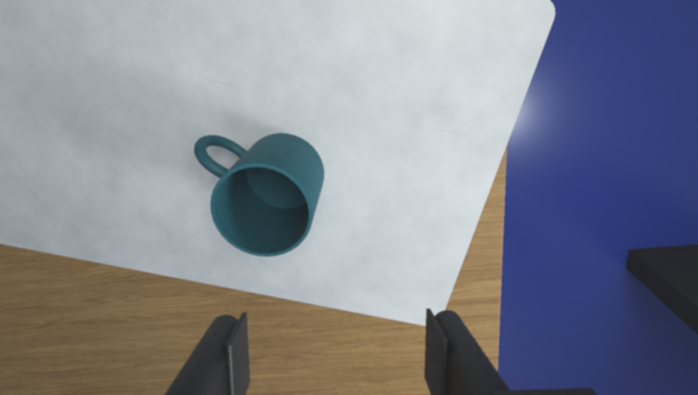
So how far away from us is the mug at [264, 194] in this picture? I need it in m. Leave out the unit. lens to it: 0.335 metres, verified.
0.335
